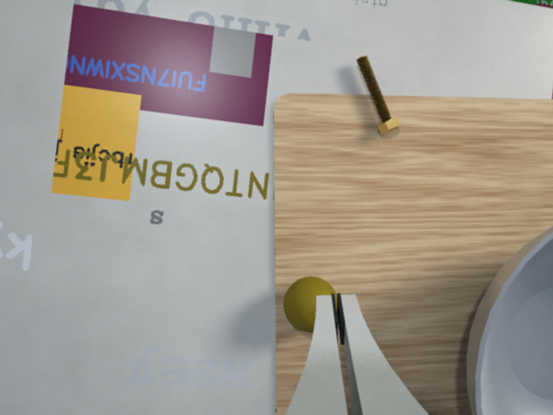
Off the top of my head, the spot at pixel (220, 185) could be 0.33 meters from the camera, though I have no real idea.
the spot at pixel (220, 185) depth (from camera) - 0.286 meters
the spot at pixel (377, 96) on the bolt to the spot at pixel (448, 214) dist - 0.094 meters
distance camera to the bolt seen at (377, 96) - 0.28 meters
